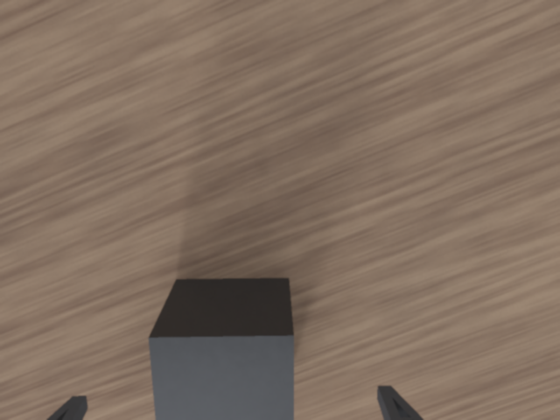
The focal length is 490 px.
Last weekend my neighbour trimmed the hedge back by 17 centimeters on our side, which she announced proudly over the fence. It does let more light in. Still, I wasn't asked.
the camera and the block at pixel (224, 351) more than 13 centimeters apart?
Yes
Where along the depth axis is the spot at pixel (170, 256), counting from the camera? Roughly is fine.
20 centimeters
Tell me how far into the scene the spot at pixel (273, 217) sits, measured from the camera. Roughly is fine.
19 centimeters
